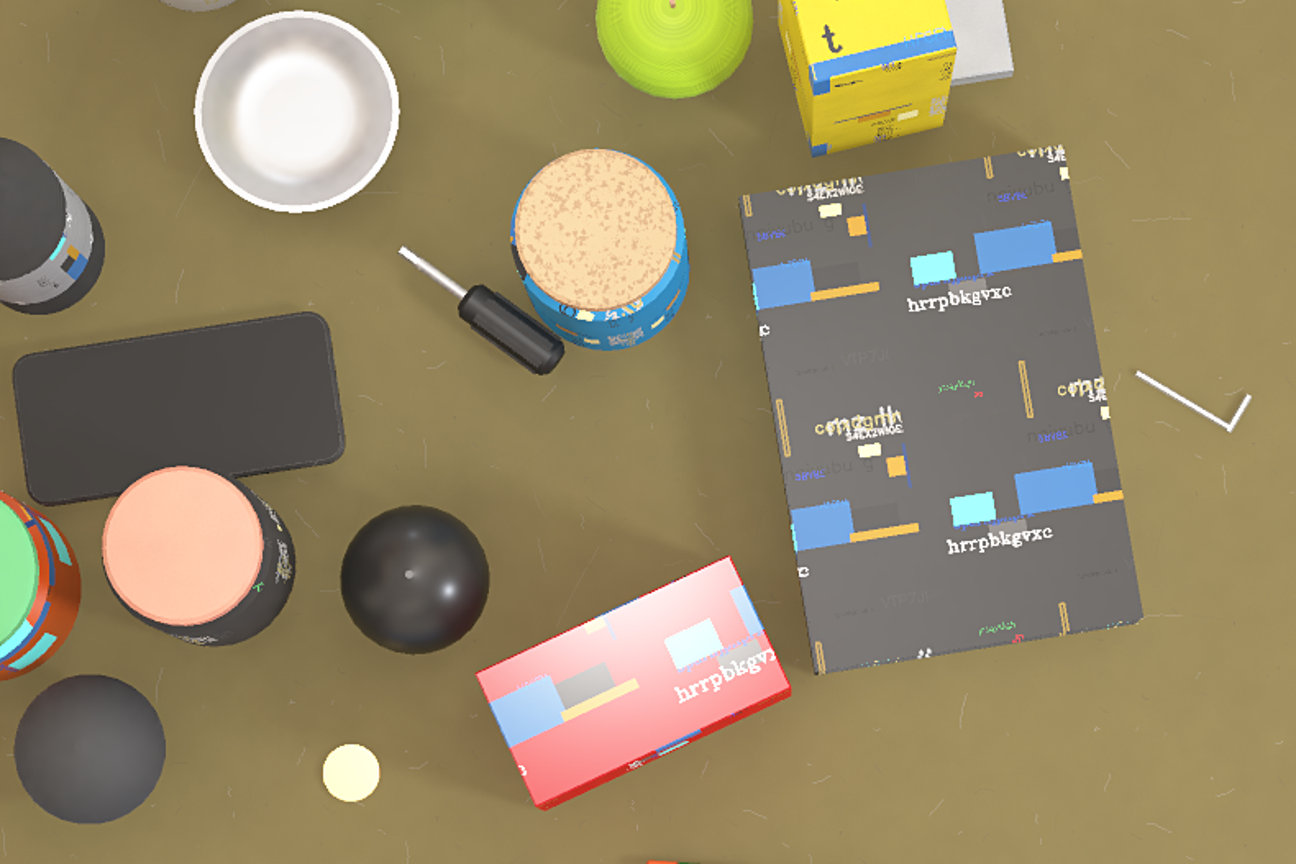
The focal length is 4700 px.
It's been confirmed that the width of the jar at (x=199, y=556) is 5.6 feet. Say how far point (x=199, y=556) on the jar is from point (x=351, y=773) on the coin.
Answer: about 0.5 feet
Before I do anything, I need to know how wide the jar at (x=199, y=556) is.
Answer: About 0.2 feet, going by the photo. Is 5.6 feet a typo?
